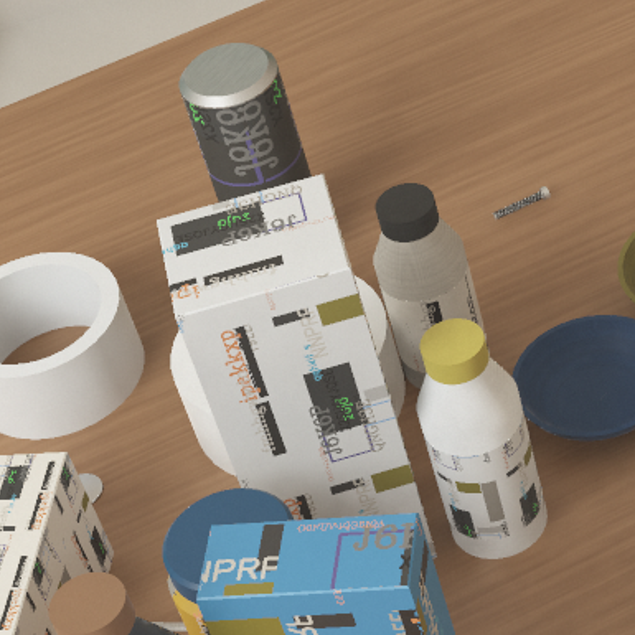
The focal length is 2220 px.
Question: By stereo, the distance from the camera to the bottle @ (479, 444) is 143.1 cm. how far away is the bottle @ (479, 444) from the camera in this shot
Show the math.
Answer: Distance from the camera = 143.1 cm (from the question)
So the depth is 143.1 cm.
